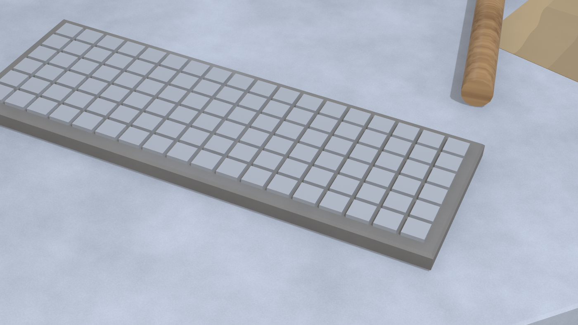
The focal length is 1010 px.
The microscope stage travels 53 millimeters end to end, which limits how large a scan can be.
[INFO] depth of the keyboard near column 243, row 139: 717 millimeters.
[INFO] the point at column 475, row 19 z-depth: 858 millimeters.
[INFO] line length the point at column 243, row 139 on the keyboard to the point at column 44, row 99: 151 millimeters.
